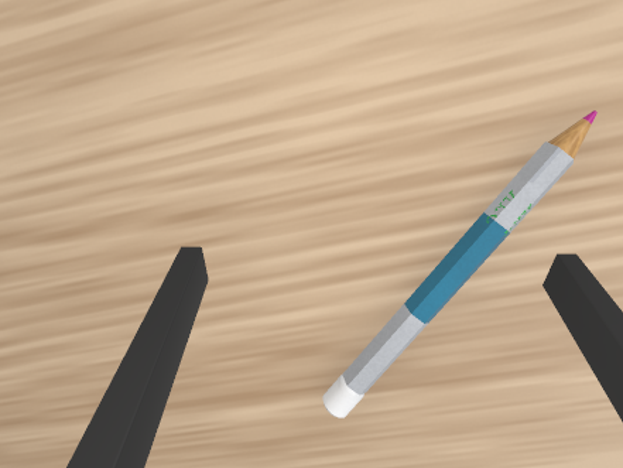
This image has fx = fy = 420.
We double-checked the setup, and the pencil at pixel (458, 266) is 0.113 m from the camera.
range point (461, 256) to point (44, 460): 0.171 m
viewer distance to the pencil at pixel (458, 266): 0.113 m
